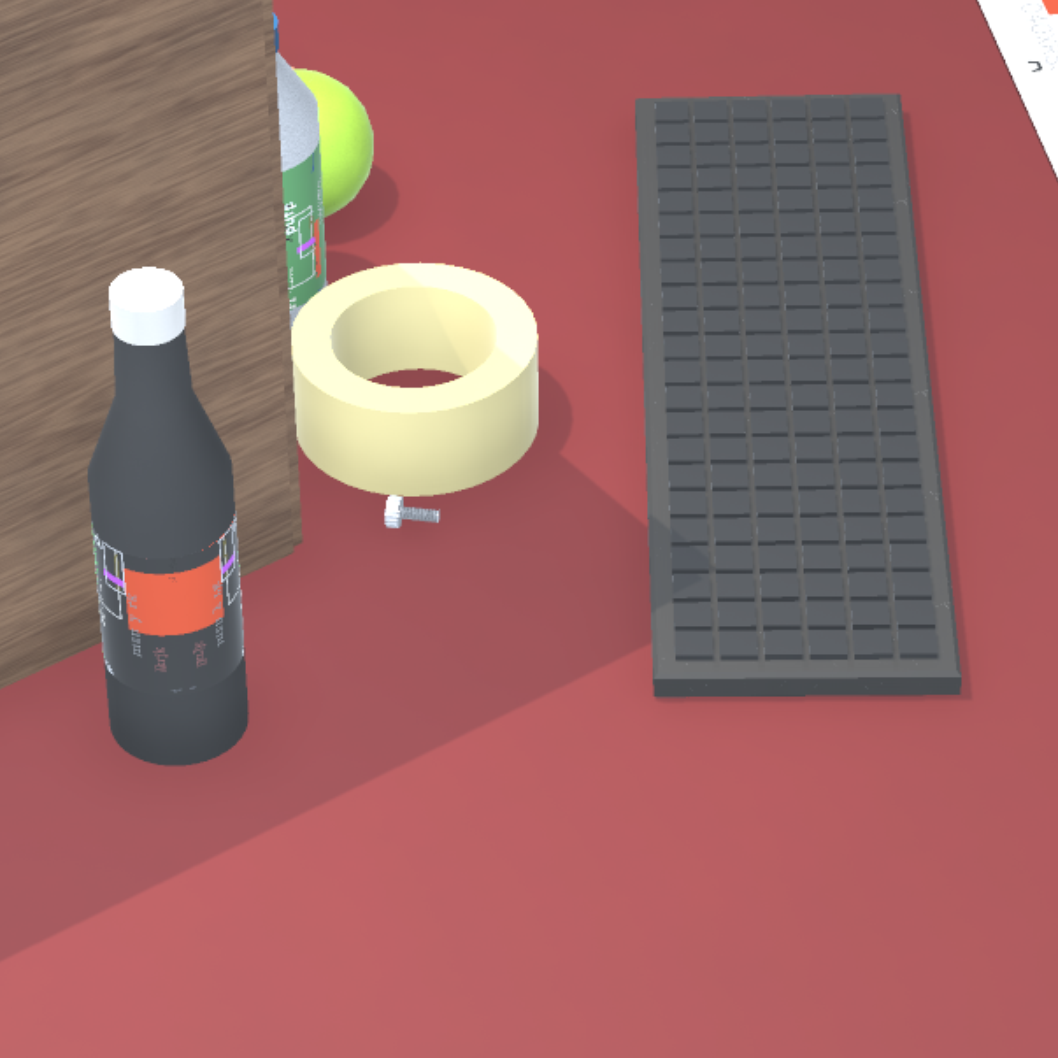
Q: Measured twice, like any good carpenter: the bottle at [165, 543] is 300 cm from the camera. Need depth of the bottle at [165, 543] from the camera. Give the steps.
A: Depth = 300.0 cm (as stated)
There's nothing to calculate: the depth is 300.0 cm.
